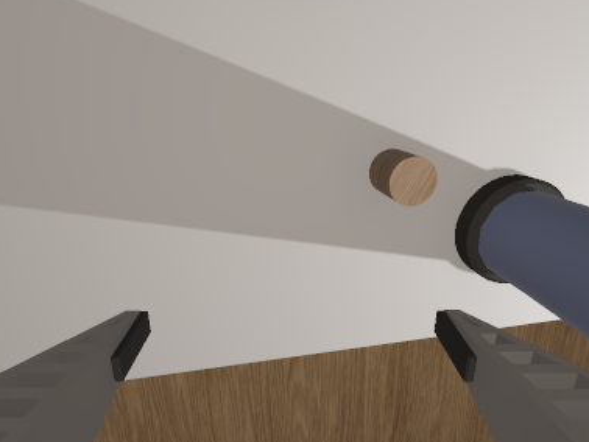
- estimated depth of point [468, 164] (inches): 12.7
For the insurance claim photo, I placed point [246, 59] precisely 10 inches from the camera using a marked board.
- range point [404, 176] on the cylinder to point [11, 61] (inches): 9.7
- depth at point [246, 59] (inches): 10
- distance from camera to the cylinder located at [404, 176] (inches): 10.2
